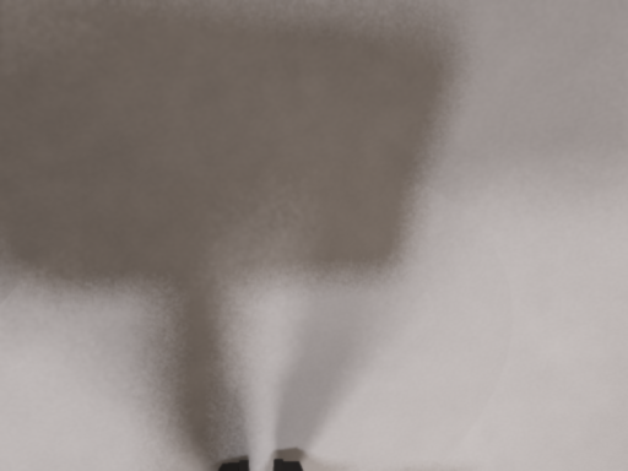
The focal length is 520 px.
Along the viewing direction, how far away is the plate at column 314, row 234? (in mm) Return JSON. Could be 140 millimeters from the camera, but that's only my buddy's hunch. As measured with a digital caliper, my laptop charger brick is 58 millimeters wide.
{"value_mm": 95}
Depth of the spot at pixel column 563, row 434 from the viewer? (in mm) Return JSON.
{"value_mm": 142}
